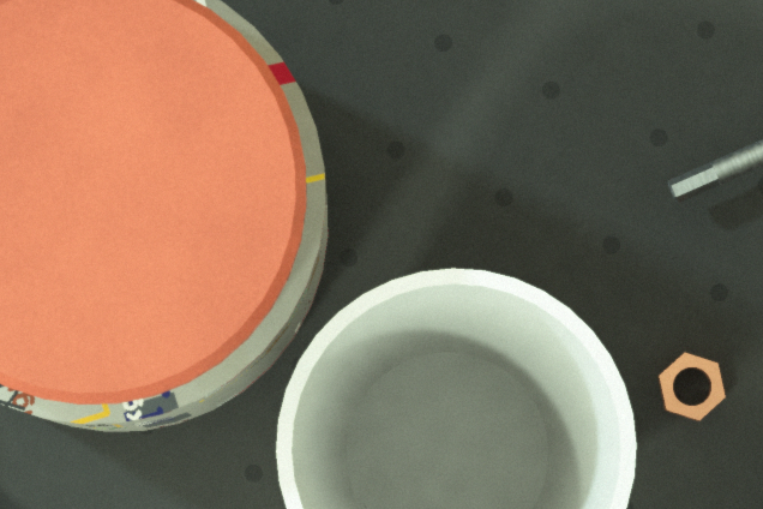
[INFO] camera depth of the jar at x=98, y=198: 43.1 inches
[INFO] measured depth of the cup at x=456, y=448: 48.5 inches
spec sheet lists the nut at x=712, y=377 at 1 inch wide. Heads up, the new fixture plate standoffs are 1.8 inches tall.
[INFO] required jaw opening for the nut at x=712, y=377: 1 inch
